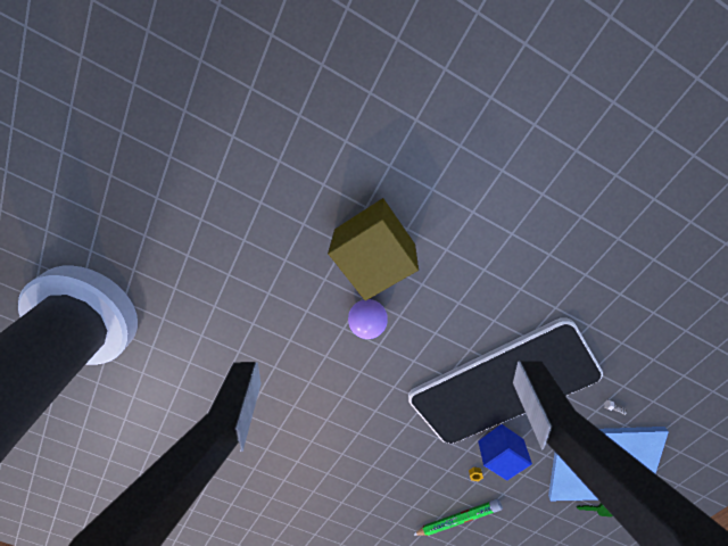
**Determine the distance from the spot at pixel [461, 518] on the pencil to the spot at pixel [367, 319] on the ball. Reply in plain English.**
Taking depth into account, the spot at pixel [461, 518] on the pencil and the spot at pixel [367, 319] on the ball are 29.1 centimetres apart.

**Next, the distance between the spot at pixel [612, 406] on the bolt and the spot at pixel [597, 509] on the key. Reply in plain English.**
The segment joining the spot at pixel [612, 406] on the bolt and the spot at pixel [597, 509] on the key has a length of 15.5 centimetres.

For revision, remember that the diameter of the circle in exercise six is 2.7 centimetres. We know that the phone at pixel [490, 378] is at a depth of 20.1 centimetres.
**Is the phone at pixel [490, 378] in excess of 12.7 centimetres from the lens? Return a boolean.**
true

